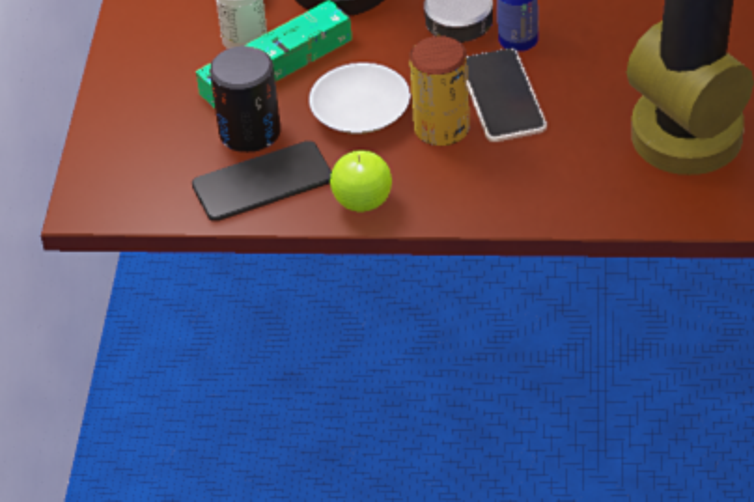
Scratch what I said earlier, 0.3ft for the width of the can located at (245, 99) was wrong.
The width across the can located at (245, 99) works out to 0.2ft.
